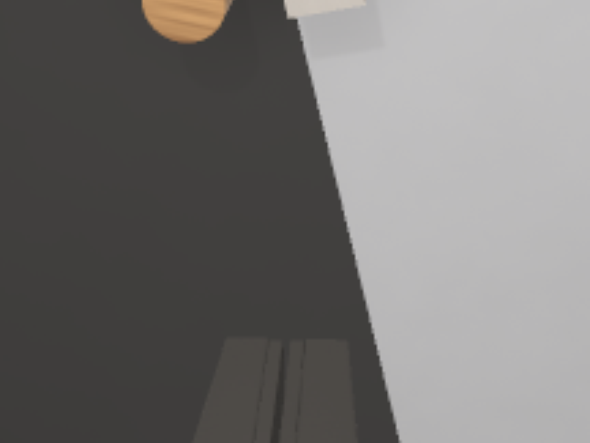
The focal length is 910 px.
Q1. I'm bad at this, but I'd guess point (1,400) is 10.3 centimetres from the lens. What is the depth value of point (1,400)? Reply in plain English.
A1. I'd estimate 57.3 centimetres.

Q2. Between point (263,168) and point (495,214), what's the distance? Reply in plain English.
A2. I'd say 12.5 centimetres.

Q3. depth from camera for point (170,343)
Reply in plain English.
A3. I'd say 53.9 centimetres.

